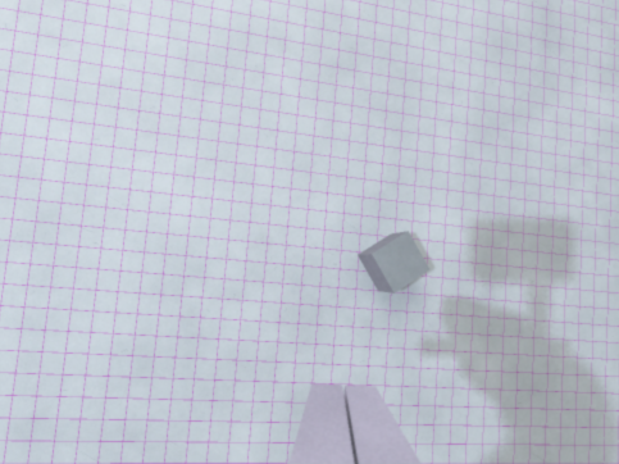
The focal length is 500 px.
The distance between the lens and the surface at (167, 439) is 366 millimeters.
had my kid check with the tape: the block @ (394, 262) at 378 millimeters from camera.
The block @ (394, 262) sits 378 millimeters from the camera.
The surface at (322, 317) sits 398 millimeters from the camera.
